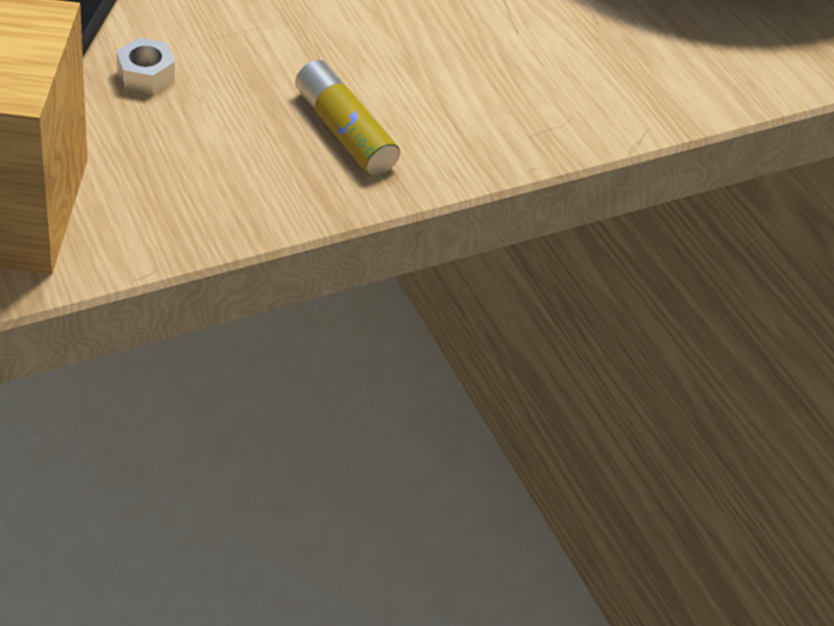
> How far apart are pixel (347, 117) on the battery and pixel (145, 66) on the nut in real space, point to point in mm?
Approx. 84 mm.
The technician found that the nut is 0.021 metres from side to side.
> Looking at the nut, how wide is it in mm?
21 mm.
